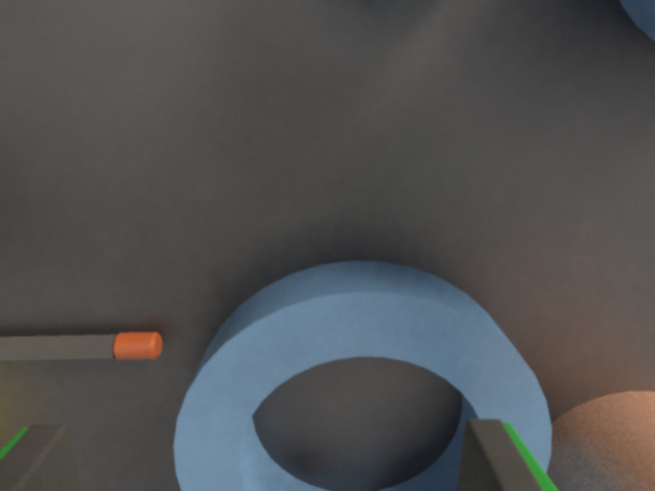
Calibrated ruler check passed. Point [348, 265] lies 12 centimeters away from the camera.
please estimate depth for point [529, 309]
12.9 centimeters.
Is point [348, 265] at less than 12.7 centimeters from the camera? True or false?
true
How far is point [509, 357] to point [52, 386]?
I get 13.3 centimeters.
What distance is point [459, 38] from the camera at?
That's 10.6 centimeters.
